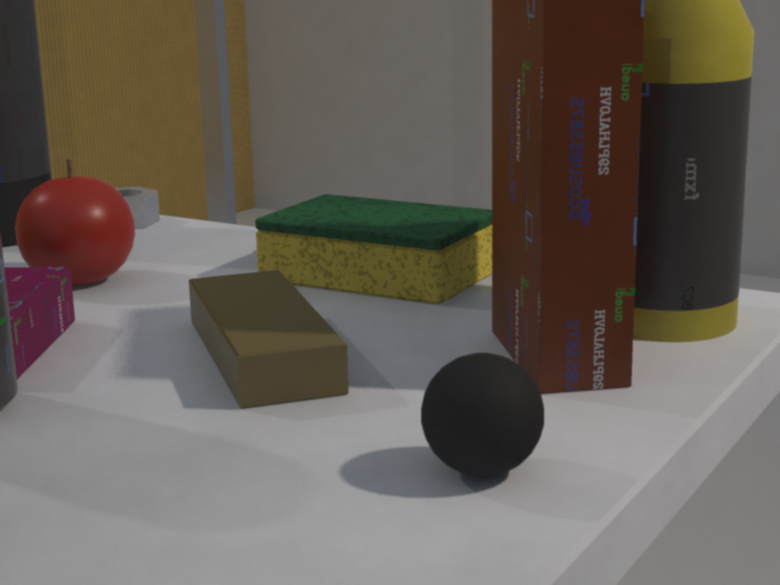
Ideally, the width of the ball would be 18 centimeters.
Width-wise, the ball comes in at 4.1 centimeters.
